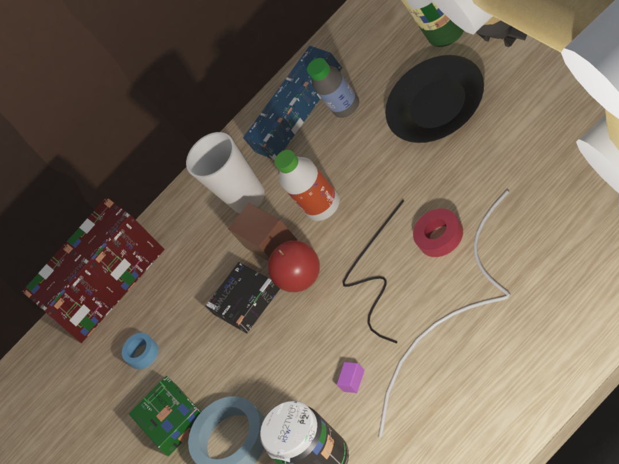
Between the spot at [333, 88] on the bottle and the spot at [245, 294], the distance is 0.3m.
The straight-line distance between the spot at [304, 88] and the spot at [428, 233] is 0.3m.
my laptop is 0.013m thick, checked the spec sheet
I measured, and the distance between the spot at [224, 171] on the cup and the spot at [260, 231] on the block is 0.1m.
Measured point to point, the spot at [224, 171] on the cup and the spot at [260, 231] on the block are 0.1m apart.
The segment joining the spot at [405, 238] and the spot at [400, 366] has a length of 0.2m.
